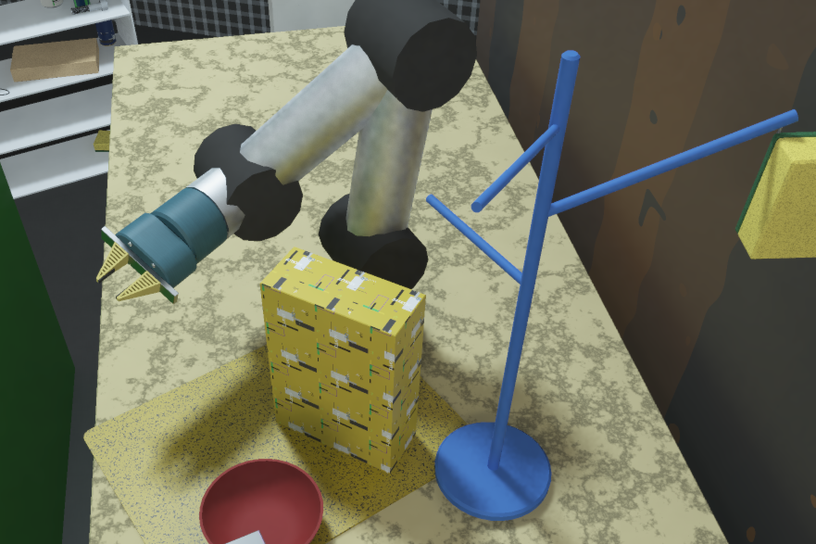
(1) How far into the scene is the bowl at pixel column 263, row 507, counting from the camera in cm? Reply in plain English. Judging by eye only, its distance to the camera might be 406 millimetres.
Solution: Estimated at 95.1 centimetres.
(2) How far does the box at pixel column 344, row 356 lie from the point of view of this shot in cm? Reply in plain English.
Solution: Close to 87.9 centimetres.
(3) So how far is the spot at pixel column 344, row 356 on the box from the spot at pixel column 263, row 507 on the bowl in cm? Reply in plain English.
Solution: It's about 20.1 centimetres.
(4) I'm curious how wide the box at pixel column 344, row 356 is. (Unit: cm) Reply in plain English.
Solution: It measures about 17.7 centimetres.
